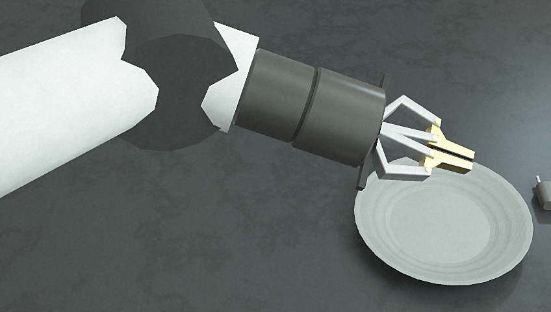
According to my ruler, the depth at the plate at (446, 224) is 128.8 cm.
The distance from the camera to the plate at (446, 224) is 128.8 cm.
